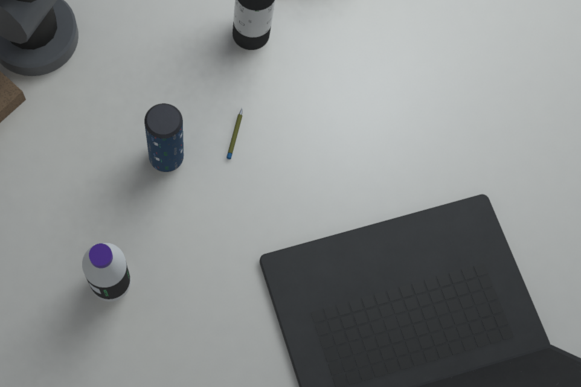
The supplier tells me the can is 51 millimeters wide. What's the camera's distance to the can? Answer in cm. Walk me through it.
Actual size = 5.1 cm (your figure)
Opposite edges: (146, 138), (183, 137)
Size in pixels = sqrt((183 - 146)^2 + (138 - 137)^2) = 37 px
Focal length: about 850 px
Depth = focal length * actual size / size in pixels = 850 * 5.1 / 37 = 117.2 cm
